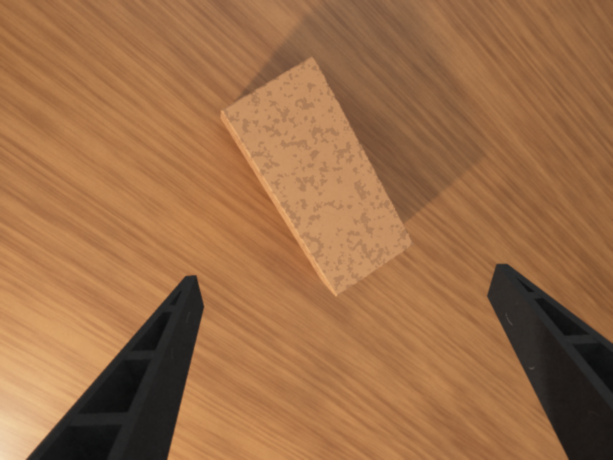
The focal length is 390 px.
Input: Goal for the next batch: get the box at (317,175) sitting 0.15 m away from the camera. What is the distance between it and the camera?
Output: It's 0.212 m away.
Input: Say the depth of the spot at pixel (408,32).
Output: Roughly 0.245 m from the viewpoint.
